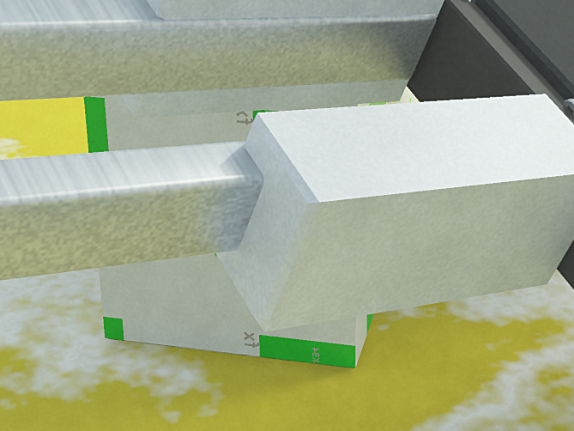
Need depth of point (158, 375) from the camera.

33.3 cm.

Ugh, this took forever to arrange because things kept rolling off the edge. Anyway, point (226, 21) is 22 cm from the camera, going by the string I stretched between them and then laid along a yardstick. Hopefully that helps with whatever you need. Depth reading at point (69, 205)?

17.5 cm.

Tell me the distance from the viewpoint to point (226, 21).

22 cm.

